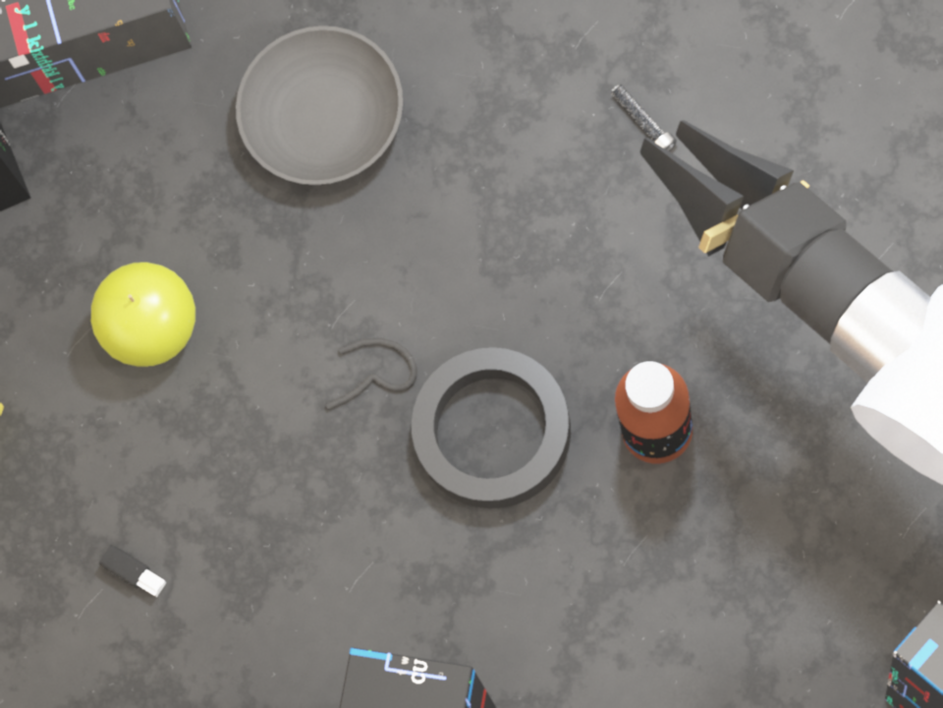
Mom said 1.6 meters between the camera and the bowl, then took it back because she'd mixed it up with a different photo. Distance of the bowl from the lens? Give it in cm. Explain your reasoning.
Real size: about 11.6 cm
Opposite edges: (261, 163), (377, 47)
Apparent size = sqrt((377 - 261)^2 + (163 - 47)^2) = 164 px
Focal length: about 2960 px
Distance from the camera = focal length * real size / apparent size = 2960 * 11.6 / 164 = 209.4 cm
